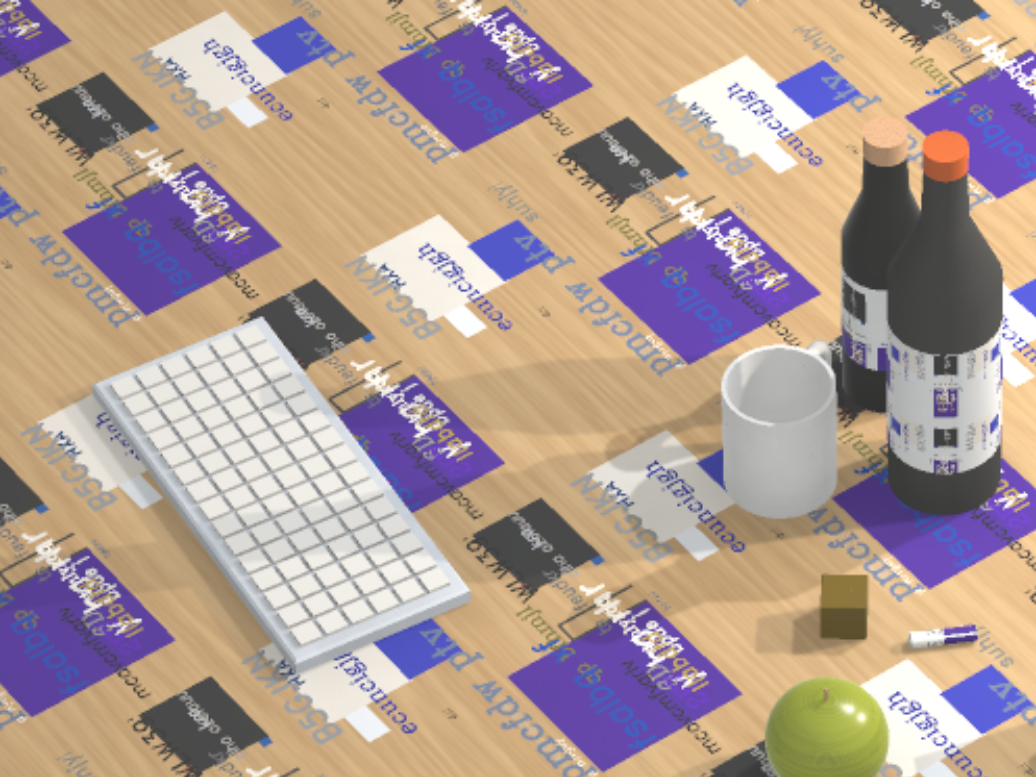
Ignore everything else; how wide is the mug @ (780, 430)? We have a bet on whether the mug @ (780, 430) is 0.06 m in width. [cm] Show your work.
Depth ~ 488.3 cm
Opposite edges: (724, 431), (835, 428)
Span in the image = sqrt((835 - 724)**2 + (431 - 428)**2) = 111 px
Focal length ~ 7380 px
Actual span = depth * span in the image / focal length = 488.3 * 111 / 7380 = 7.3 cm
